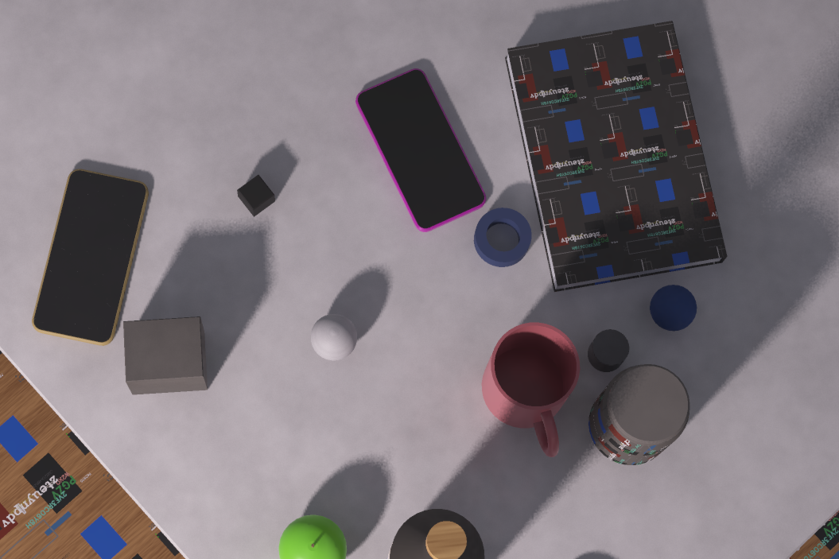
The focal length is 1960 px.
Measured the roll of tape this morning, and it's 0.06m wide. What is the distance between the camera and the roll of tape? about 2.13m
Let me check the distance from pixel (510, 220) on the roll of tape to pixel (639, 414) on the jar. about 0.28m
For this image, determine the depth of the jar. about 1.96m
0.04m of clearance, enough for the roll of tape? nope
